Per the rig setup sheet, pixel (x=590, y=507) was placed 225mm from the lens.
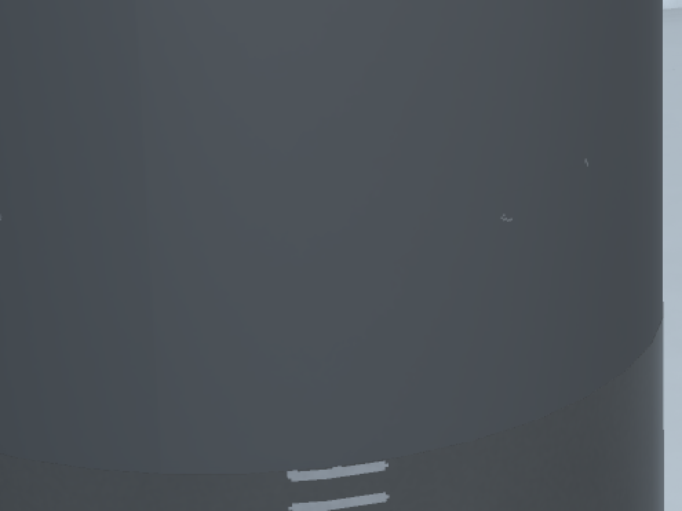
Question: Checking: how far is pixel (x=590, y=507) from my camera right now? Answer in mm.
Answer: The camera is 225mm from pixel (x=590, y=507).

